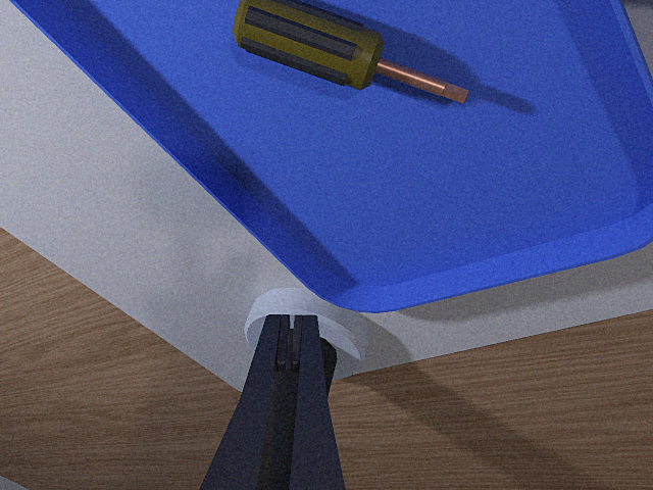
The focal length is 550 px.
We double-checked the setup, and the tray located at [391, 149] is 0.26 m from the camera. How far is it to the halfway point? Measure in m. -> 0.13 m
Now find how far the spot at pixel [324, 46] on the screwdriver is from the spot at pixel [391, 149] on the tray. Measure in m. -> about 0.071 m
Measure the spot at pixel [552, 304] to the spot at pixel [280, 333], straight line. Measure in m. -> about 0.232 m
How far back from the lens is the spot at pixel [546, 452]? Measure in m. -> about 0.455 m
